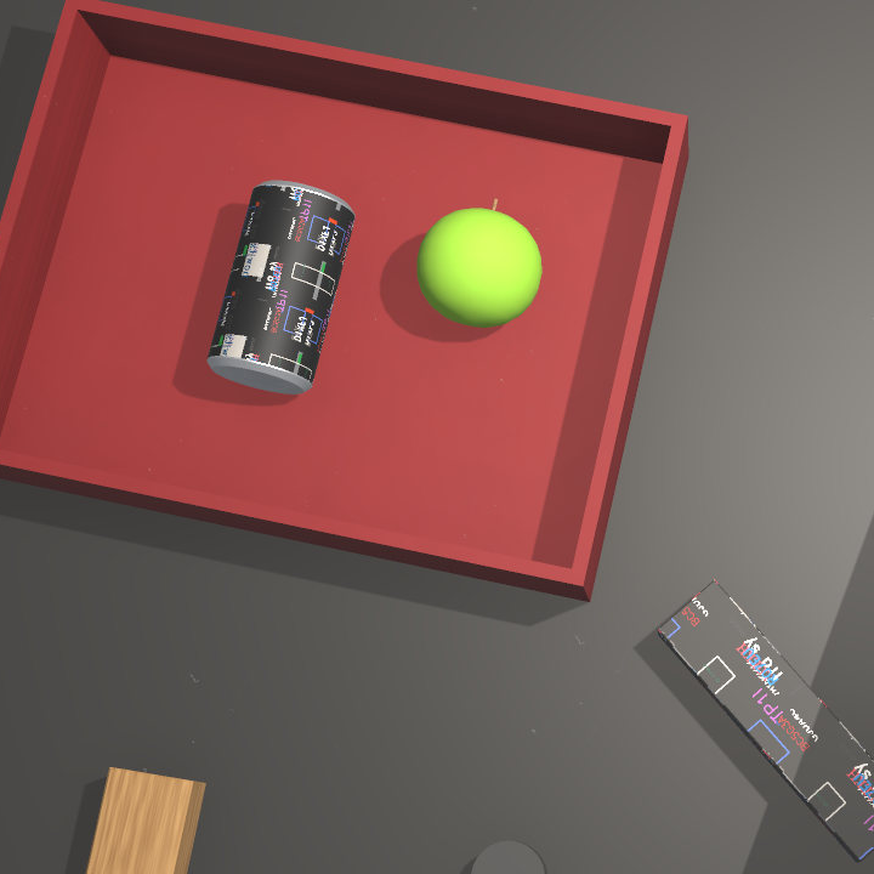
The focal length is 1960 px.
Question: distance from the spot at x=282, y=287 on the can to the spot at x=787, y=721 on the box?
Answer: Approximately 40.6 cm.

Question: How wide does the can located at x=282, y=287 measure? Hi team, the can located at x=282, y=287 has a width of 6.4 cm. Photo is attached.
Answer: The answer is 6.4 cm.

